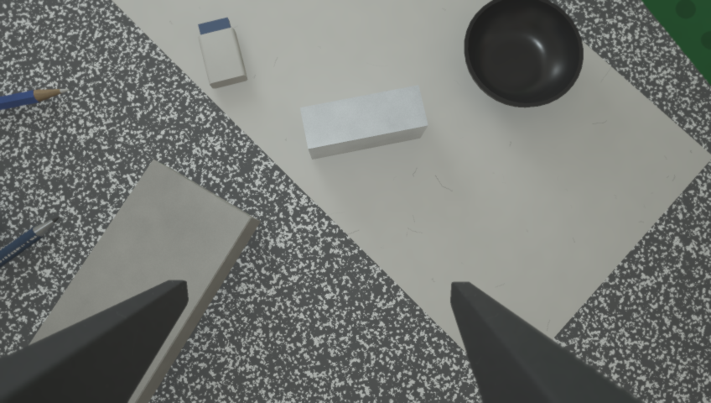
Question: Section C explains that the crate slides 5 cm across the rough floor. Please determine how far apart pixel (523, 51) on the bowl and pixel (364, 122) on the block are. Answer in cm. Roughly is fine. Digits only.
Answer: 15

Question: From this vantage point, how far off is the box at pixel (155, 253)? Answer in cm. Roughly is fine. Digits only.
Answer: 28

